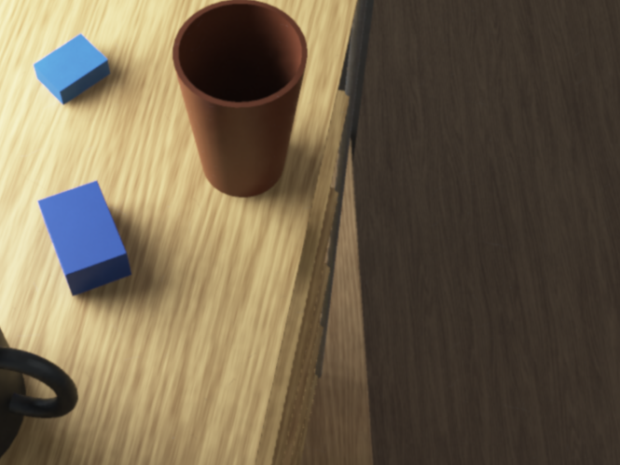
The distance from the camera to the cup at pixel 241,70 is 63 cm.
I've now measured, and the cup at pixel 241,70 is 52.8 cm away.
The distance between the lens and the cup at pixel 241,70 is 52.8 cm.
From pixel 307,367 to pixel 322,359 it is 21.4 cm.
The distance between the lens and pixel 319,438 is 111.2 cm.
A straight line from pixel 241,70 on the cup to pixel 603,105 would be 186.9 cm long.
